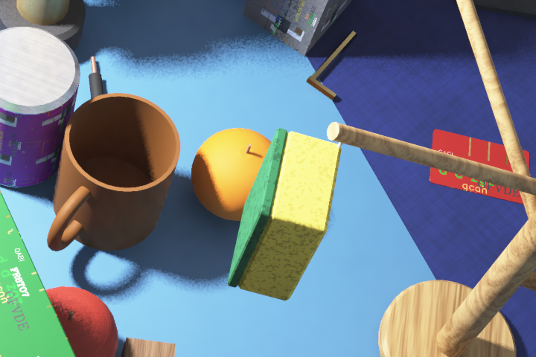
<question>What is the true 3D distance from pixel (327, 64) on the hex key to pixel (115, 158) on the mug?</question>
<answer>I'd say 20.7 centimetres.</answer>
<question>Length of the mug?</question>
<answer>It comes to about 11.9 centimetres.</answer>
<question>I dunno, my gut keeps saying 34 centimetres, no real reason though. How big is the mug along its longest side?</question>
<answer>My estimate is 11.9 centimetres.</answer>
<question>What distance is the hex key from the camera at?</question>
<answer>I'd estimate 116.5 centimetres.</answer>
